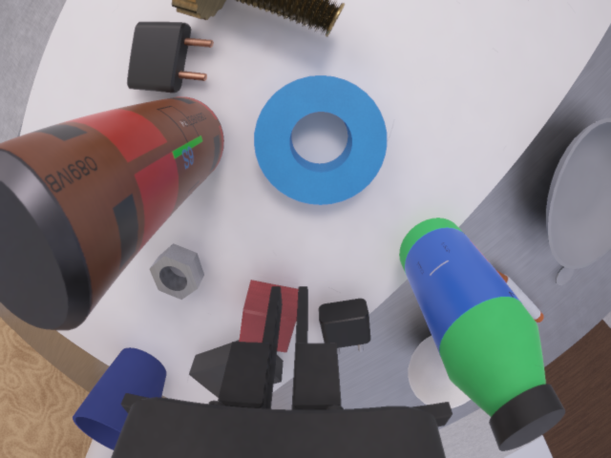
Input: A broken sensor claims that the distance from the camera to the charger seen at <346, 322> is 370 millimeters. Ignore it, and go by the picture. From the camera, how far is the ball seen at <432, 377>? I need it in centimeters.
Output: about 19.6 cm
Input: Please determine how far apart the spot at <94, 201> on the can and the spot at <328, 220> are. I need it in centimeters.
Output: about 14.8 cm
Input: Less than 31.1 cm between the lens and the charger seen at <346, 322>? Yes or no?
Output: yes
